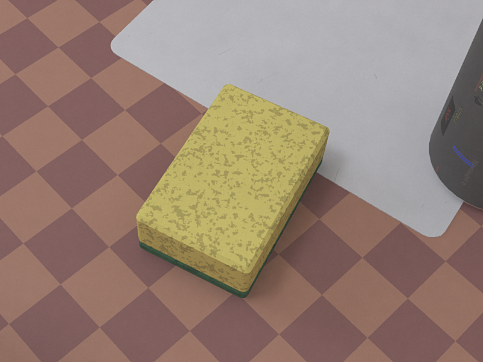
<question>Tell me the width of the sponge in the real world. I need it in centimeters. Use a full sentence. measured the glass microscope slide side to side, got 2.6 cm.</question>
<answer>For the sponge, the width is 6.1 cm.</answer>
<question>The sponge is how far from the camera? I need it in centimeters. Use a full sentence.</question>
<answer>The depth of the sponge is 37.1 cm.</answer>
